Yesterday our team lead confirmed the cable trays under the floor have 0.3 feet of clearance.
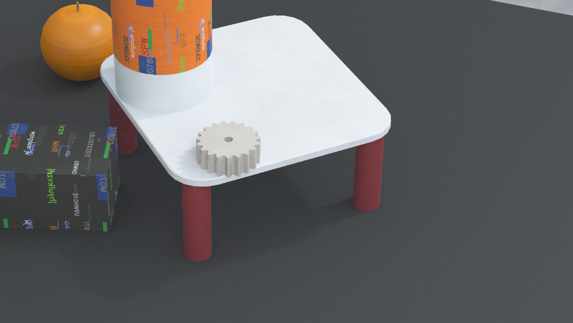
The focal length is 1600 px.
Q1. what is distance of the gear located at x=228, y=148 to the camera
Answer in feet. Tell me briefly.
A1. The range from the camera to the gear located at x=228, y=148 is 4.4 feet.

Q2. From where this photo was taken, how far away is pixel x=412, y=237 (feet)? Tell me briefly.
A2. Relative to the camera, pixel x=412, y=237 sits at a depth of 4.7 feet.

